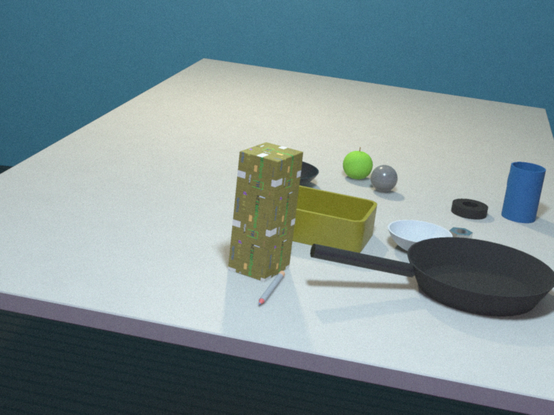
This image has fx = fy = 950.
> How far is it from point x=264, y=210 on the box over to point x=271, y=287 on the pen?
12 centimeters
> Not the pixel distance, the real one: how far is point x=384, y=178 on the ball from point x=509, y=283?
45 centimeters
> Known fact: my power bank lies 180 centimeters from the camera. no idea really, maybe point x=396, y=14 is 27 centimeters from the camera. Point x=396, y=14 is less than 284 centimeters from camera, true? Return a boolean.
false
